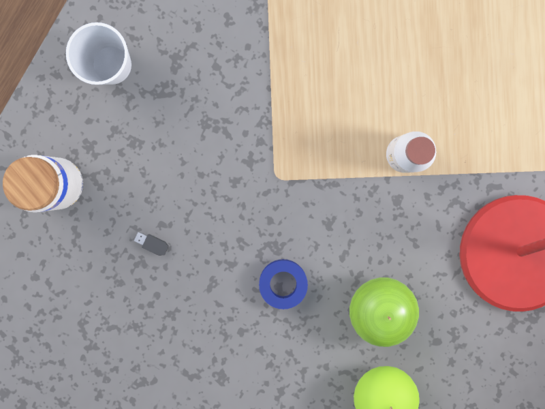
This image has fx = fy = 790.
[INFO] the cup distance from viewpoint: 946 mm.
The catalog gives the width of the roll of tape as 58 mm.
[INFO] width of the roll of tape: 58 mm.
